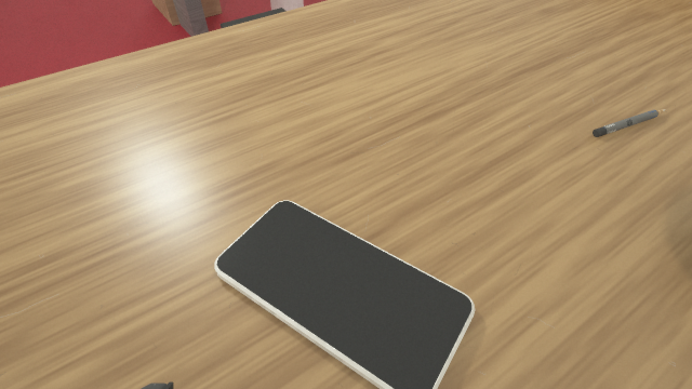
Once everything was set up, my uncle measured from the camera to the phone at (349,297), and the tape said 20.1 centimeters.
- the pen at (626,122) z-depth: 30.2 centimeters.
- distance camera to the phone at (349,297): 20.1 centimeters.
